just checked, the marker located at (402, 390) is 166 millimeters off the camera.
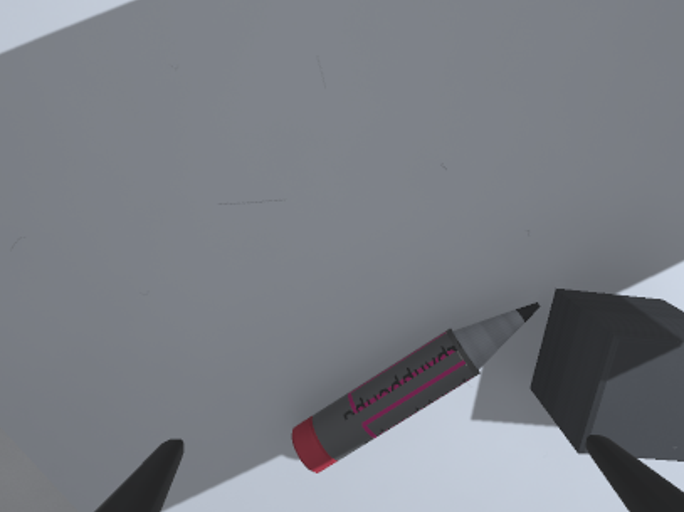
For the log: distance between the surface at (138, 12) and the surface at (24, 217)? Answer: 69 millimeters
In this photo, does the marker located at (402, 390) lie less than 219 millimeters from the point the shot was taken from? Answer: yes
